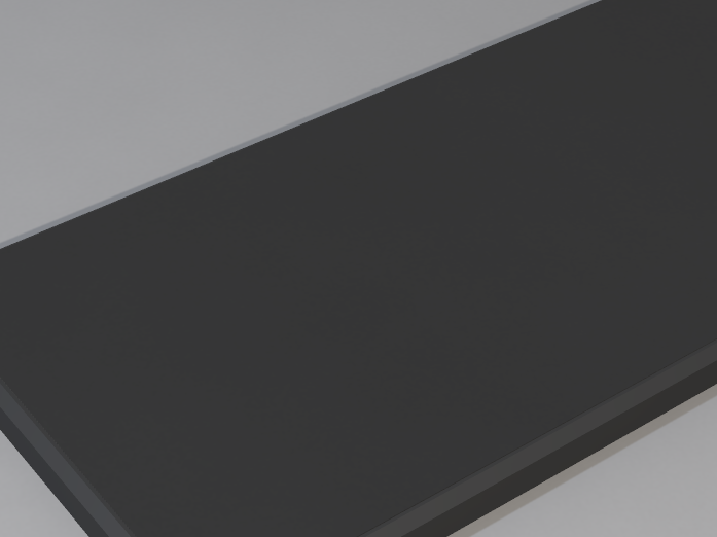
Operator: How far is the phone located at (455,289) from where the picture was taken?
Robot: 0.27 m.
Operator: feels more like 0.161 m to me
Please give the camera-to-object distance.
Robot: 0.27 m.
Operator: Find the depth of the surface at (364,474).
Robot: 0.243 m.
